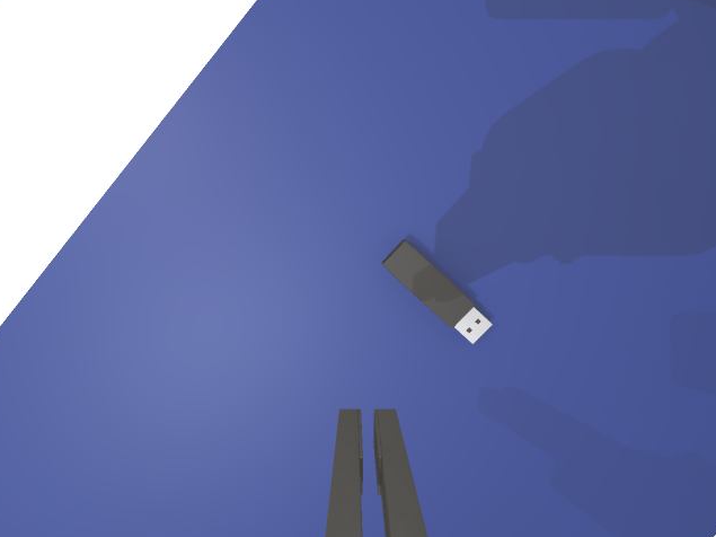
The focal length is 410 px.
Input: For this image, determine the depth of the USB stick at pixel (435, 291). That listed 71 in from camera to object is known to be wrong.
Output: 7 in
